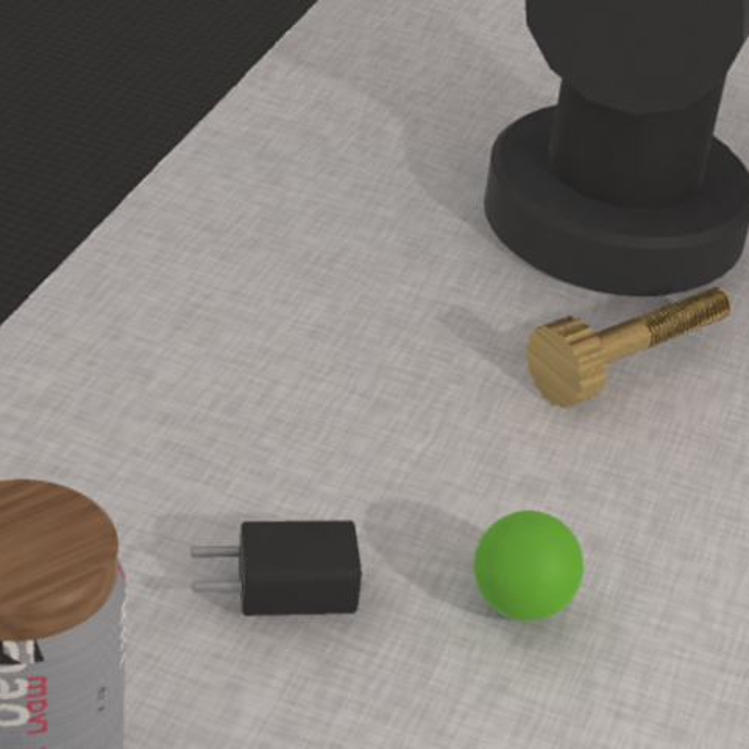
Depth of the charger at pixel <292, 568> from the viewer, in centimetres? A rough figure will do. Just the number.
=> 72
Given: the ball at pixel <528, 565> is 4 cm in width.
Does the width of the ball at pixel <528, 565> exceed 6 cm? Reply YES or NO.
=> NO.
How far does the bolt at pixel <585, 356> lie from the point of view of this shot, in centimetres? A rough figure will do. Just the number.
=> 80
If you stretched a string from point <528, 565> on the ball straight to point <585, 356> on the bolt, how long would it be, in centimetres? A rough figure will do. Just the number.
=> 14
